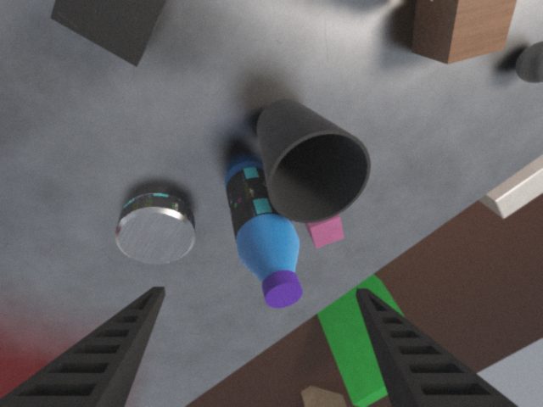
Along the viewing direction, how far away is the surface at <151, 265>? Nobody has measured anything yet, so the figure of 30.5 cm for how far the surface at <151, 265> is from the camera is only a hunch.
Roughly 40.6 cm.
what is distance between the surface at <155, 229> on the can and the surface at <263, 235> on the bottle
Roughly 14.3 cm.
